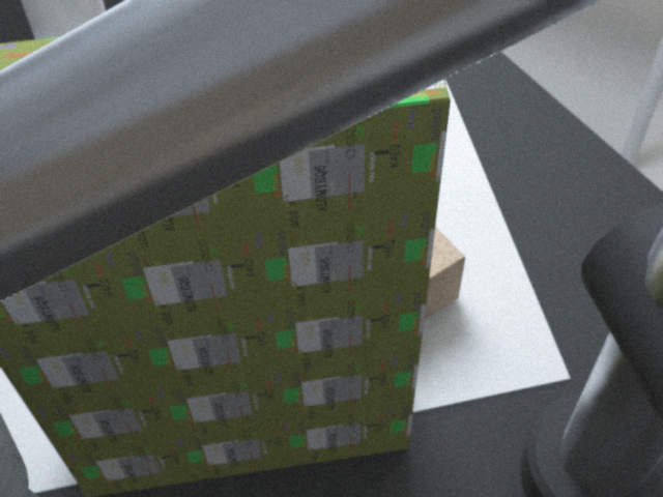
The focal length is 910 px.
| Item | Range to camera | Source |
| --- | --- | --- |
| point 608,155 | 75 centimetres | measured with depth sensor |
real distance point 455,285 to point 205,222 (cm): 31
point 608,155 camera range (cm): 75
